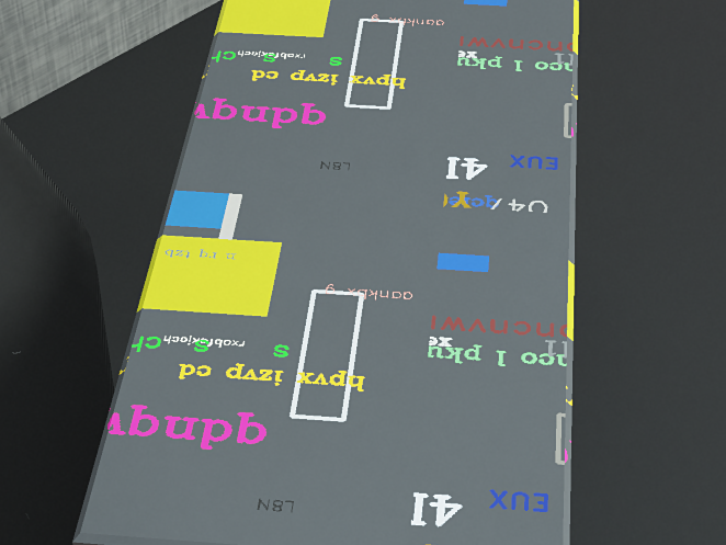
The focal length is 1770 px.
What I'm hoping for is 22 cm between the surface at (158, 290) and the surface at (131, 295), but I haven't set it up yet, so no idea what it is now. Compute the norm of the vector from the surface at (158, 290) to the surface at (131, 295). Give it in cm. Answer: They're about 29.6 cm apart.
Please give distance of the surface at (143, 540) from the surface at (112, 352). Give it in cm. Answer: That's roughly 30.9 cm.
